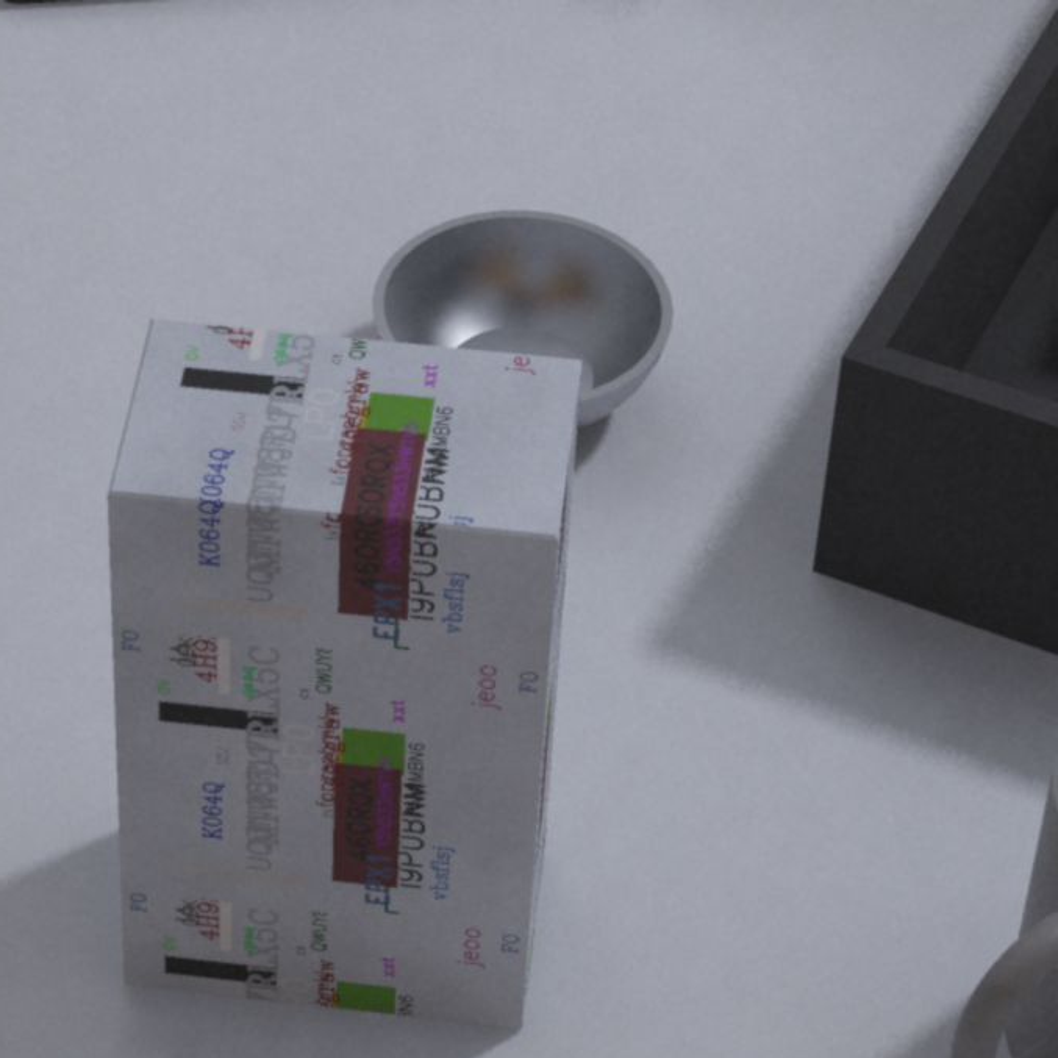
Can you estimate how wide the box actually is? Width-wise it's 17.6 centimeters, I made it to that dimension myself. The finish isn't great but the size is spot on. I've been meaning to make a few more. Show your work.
Physical span ~ 17.6 cm (your figure)
Answer: 17.6 cm
